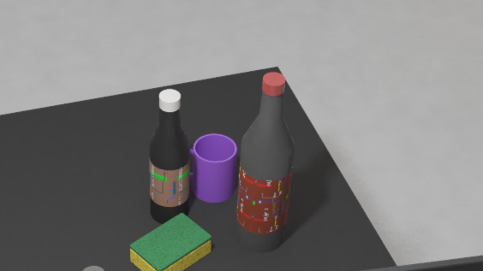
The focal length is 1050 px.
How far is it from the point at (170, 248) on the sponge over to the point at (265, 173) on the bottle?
Going straight from the point at (170, 248) on the sponge to the point at (265, 173) on the bottle covers 0.19 meters.
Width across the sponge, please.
The sponge measures 0.07 meters across.
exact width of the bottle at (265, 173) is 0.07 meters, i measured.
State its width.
For the bottle at (265, 173), the width is 0.07 meters.
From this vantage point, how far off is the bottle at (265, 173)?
The camera sees the bottle at (265, 173) at a depth of 1.4 meters.
